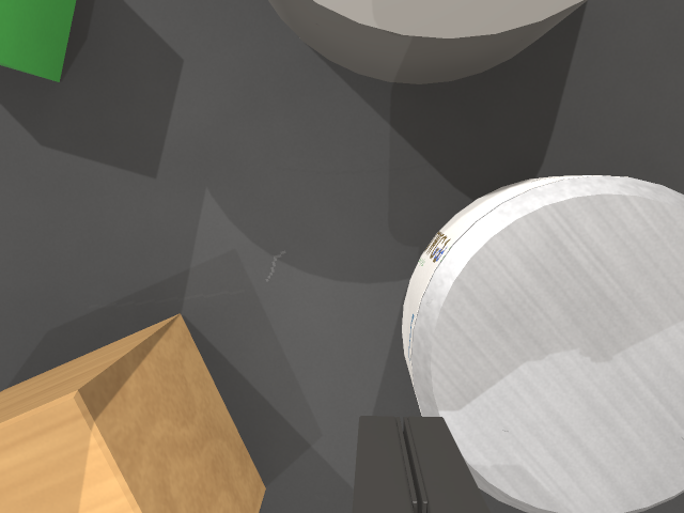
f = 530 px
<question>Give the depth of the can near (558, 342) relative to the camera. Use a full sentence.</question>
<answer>Along the camera's viewing axis, the can near (558, 342) is 122 millimeters out.</answer>
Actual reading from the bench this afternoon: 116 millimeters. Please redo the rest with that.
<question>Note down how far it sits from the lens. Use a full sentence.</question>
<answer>The distance between the lens and the can near (558, 342) is 116 millimeters.</answer>
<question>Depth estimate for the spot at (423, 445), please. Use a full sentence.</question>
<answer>The z-distance from the camera to the spot at (423, 445) is 84 millimeters.</answer>
